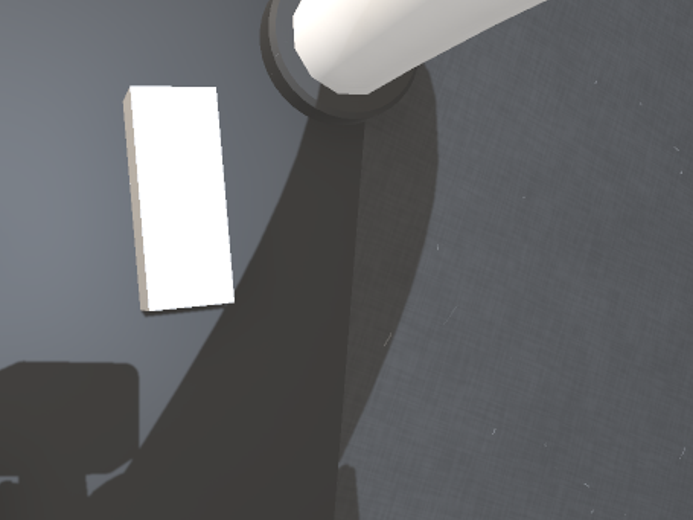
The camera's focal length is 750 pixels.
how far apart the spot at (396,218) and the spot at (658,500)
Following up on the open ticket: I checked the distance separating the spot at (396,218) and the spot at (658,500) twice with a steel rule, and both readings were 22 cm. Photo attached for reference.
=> 22 cm
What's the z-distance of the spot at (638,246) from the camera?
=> 41.2 cm
